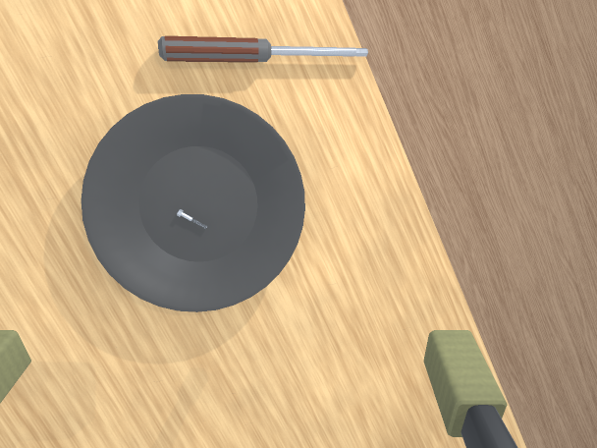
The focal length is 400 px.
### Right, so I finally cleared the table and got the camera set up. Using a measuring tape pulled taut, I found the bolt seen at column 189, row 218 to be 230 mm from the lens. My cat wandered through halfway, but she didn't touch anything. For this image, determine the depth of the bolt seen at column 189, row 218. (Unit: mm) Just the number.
230

